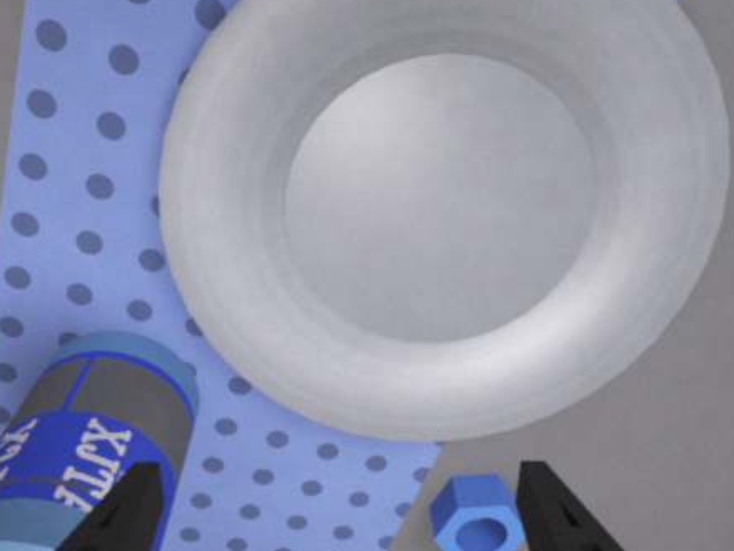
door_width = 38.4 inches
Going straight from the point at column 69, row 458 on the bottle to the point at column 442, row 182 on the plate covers 6.3 inches.
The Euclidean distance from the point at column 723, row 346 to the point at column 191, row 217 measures 9.2 inches.
